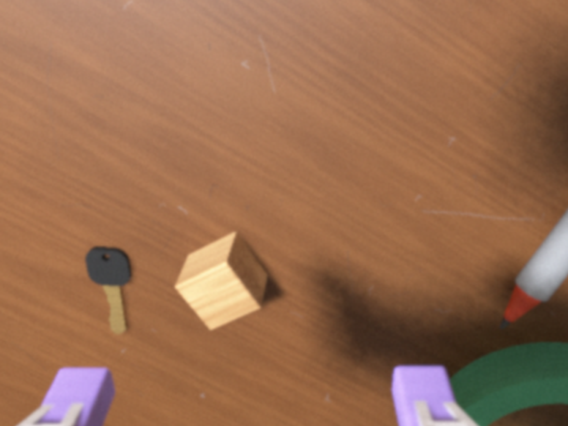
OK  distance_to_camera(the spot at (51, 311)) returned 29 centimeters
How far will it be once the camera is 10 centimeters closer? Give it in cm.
19 centimeters

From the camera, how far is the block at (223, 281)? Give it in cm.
approx. 24 centimeters

